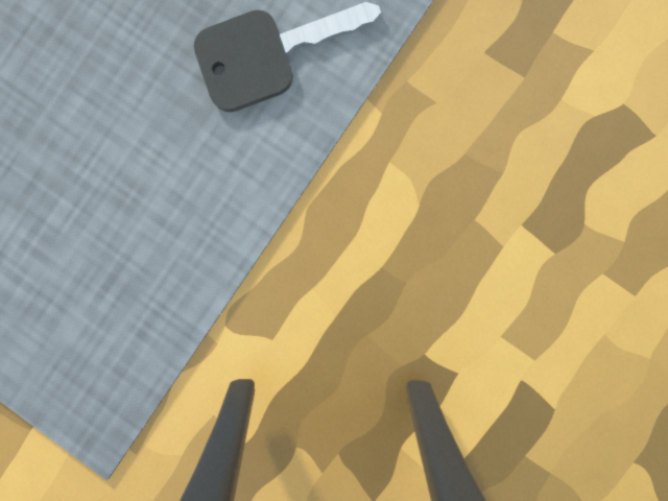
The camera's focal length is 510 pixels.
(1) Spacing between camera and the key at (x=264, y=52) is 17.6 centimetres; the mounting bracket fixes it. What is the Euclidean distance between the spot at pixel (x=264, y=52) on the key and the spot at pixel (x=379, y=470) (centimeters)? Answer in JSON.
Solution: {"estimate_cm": 15.1}
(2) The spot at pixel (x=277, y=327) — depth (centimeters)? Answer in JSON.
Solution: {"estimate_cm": 17.9}
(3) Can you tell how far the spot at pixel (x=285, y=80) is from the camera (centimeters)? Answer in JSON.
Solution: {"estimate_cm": 17.5}
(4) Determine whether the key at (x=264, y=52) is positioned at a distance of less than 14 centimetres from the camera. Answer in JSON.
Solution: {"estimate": false}
